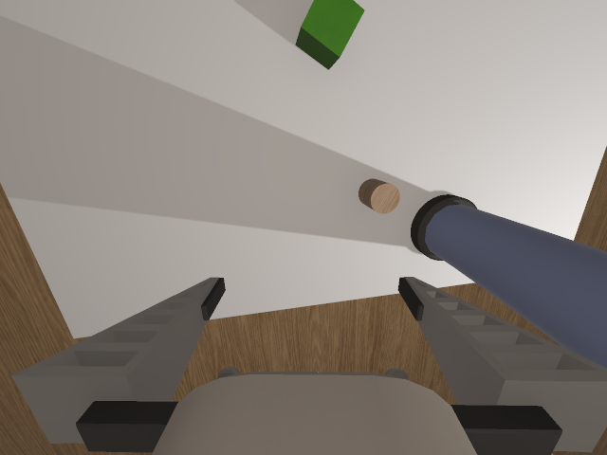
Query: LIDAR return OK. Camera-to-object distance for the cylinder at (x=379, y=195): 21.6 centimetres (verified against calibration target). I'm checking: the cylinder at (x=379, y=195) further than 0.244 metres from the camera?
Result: no
